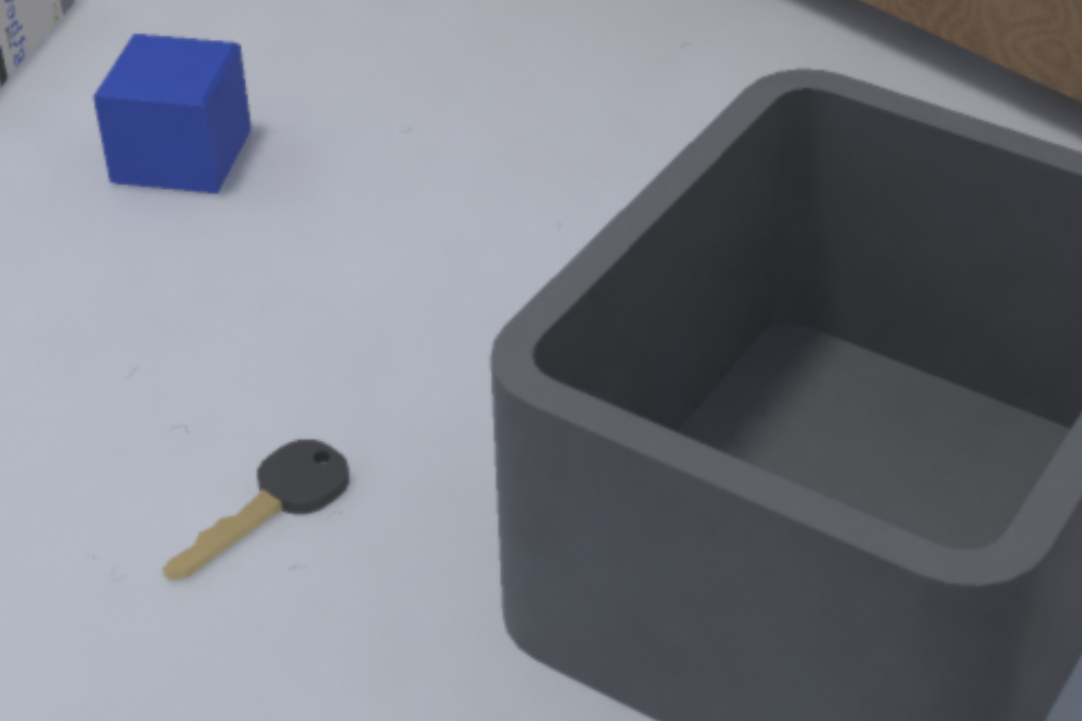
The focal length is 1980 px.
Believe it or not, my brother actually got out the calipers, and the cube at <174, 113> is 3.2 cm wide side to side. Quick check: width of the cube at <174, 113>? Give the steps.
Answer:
Actual span = 3.2 cm, as given
There's nothing to calculate: the width is 3.2 cm.
